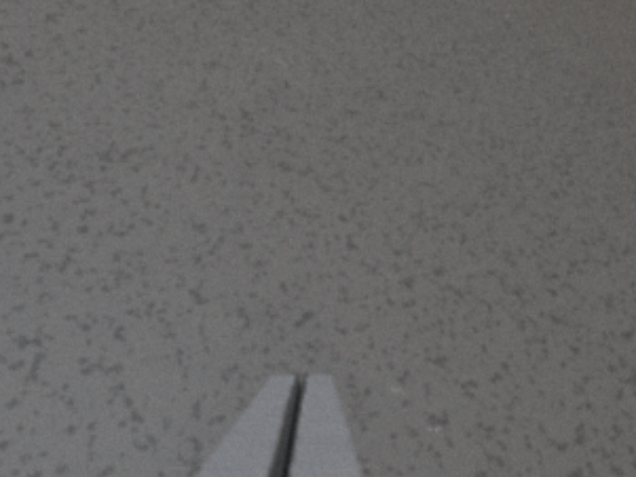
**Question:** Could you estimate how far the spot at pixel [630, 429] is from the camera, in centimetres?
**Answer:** About 18.9 centimetres

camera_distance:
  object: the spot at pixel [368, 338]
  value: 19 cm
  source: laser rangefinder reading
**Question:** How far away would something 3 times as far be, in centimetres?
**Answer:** 57 centimetres

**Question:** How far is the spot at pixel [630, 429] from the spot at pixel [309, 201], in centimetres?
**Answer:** About 14.7 centimetres

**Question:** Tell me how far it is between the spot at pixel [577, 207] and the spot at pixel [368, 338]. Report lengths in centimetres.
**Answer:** About 15.3 centimetres

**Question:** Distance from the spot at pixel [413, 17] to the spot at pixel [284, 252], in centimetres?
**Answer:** About 25 centimetres

